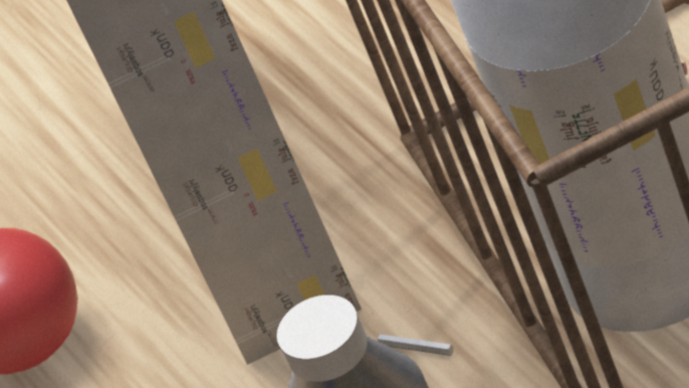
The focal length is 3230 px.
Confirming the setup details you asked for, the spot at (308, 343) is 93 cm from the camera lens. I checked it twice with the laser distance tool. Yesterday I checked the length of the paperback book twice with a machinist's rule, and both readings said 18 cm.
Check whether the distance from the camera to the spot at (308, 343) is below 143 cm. yes
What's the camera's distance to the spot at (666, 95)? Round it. 100 cm
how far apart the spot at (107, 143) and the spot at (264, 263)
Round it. 15 cm
